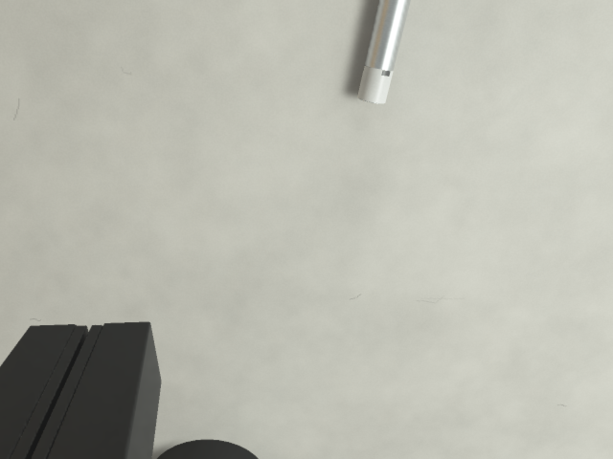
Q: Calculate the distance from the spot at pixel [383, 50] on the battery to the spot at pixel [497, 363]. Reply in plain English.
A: Measured in 3D, the distance from the spot at pixel [383, 50] on the battery to the spot at pixel [497, 363] is 22.4 cm.
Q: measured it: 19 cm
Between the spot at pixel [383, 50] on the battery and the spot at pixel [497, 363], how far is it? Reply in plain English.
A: The segment joining the spot at pixel [383, 50] on the battery and the spot at pixel [497, 363] has a length of 19 cm.
